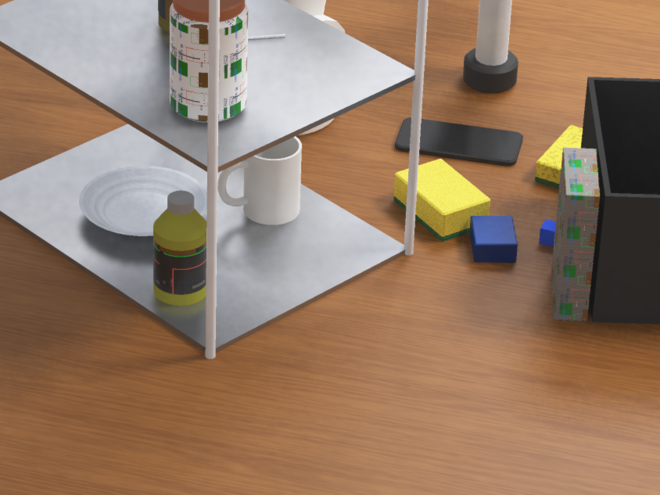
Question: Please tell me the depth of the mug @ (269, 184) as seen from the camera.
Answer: around 316 cm

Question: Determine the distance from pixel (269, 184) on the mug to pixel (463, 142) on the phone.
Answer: around 31 cm

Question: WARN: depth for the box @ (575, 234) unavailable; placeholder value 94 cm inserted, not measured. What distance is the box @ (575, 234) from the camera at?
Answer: around 299 cm

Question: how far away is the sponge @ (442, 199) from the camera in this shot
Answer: around 319 cm

